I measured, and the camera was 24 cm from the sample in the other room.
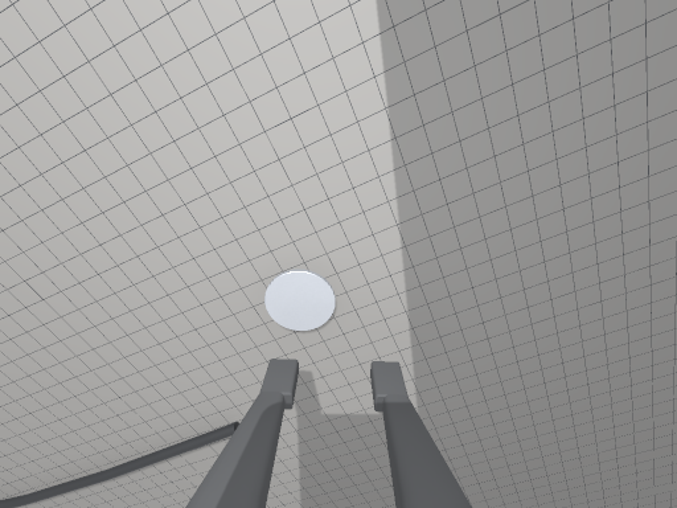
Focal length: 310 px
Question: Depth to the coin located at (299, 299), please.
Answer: around 11 cm

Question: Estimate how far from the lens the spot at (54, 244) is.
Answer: around 10 cm

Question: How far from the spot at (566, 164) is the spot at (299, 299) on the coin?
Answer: around 10 cm

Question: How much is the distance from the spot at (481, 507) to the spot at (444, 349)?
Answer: around 12 cm

